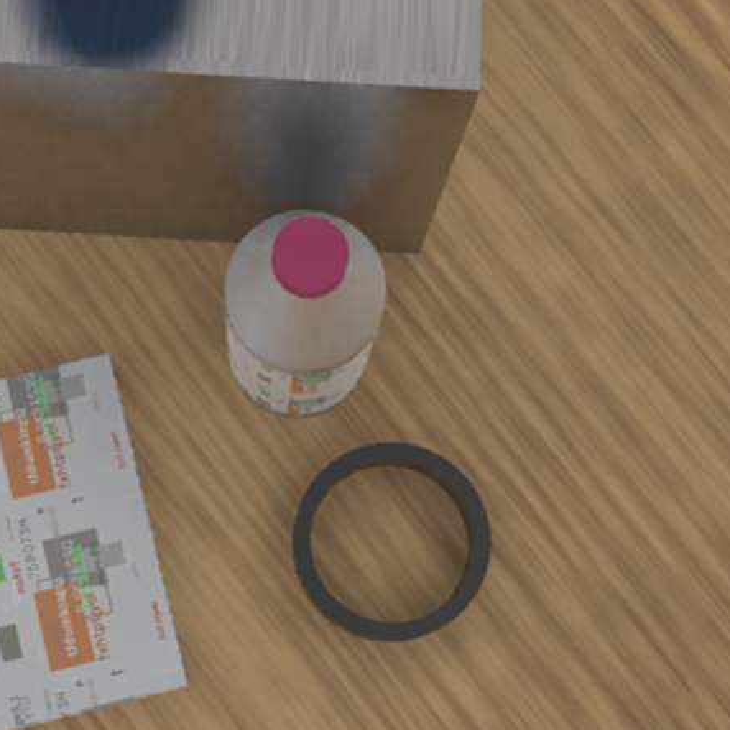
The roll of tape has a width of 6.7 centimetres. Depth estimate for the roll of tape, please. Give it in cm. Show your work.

Physical size = 6.7 cm (your figure)
Edge pixels: (293, 542), (490, 542)
Size in pixels = 490 − 293 = 197 px
Focal length ≈ 1770 px
Depth = focal length × physical size ÷ size in pixels = 1770 × 6.7 ÷ 197 = 60.2 cm
